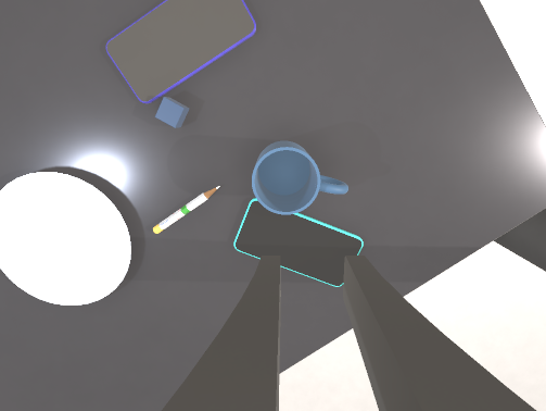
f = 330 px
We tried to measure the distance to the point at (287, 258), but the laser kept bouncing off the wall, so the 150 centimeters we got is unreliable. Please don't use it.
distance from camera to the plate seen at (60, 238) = 42 centimeters.
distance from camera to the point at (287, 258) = 42 centimeters.
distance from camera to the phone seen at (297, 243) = 42 centimeters.
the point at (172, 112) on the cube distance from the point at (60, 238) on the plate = 23 centimeters.
